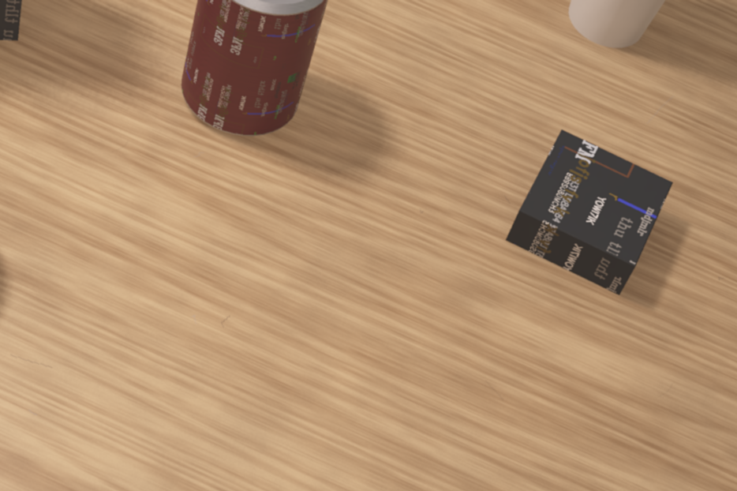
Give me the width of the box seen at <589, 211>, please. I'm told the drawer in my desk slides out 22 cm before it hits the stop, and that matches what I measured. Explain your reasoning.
Distance from the camera ≈ 105.5 cm
Opposite edges: (533, 184), (647, 239)
Span in pixels = √((647 - 533)² + (239 - 184)²) = 127 px
Focal length ≈ 1750 px
Physical span = distance from the camera · span in pixels / focal length = 105.5 · 127 / 1750 = 7.7 cm
